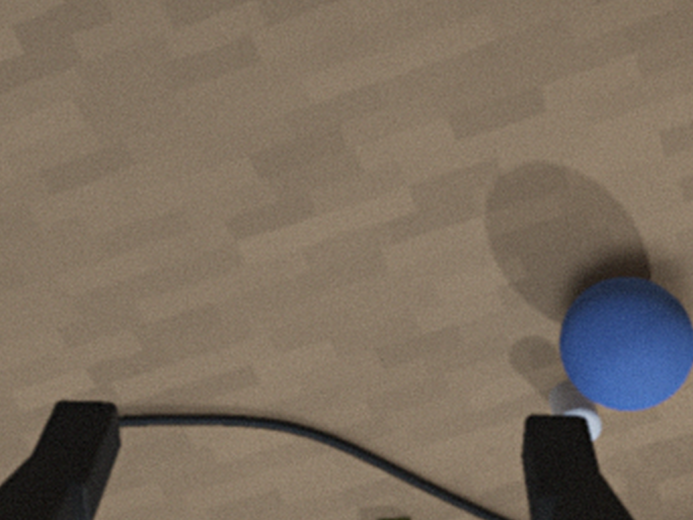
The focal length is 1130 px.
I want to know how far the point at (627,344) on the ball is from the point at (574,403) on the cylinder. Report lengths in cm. 6.1cm.
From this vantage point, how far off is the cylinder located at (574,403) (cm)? 50.4cm.
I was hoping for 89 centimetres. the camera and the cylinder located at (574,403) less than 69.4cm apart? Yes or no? Yes.
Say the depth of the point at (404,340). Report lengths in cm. 51.5cm.
